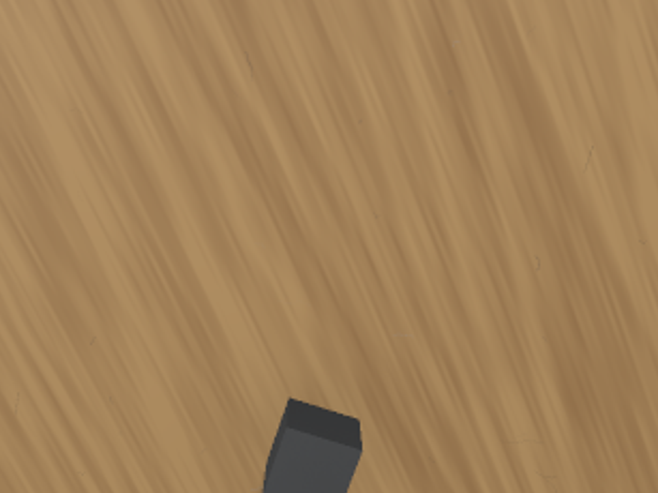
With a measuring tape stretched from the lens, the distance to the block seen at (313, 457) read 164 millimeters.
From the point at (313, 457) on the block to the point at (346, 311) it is 29 millimeters.
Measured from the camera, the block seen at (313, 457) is 164 millimeters away.
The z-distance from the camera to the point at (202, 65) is 164 millimeters.
